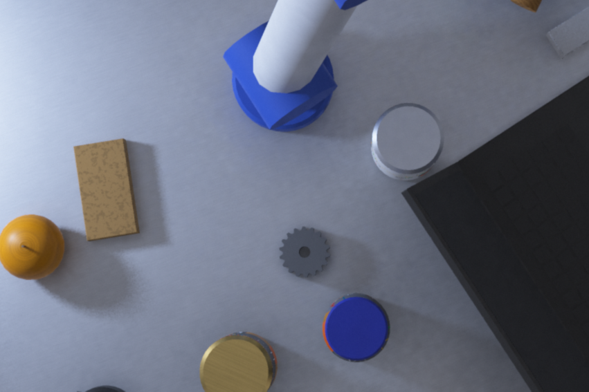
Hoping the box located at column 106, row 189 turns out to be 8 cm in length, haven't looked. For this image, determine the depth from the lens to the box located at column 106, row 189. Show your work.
Real size ≈ 10.3 cm
Opposite edges: (99, 142), (113, 236)
Size in the image = √((113 - 99)² + (236 - 142)²) = 95 px
Focal length ≈ 1550 px
Depth = focal length × real size / size in the image = 1550 × 10.3 / 95 = 168.1 cm
